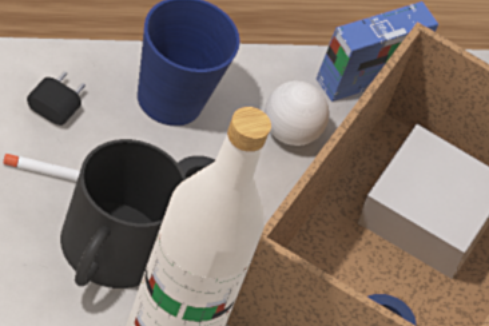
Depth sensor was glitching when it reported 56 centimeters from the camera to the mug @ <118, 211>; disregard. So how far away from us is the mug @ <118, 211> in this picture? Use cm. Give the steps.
Real span: about 13.0 cm
Edge pixels: (85, 285), (146, 143)
Apparent span = sqrt((146 - 85)^2 + (285 - 143)^2) = 155 px
Focal length: about 3060 px
Distance = focal length * real span / apparent span = 3060 * 13.0 / 155 = 256.6 cm
